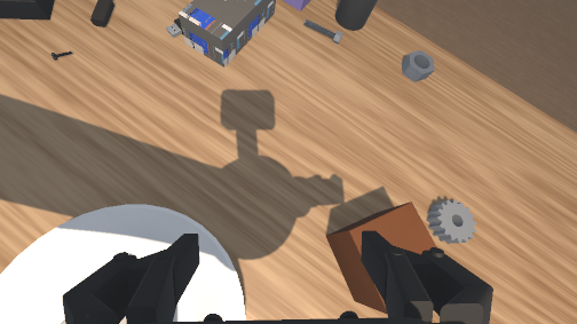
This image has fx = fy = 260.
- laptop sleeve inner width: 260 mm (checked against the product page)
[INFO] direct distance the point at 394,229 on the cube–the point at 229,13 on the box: 255 mm
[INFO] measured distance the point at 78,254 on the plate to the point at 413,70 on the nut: 381 mm
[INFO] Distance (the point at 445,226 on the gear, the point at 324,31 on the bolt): 256 mm
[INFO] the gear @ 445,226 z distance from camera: 257 mm
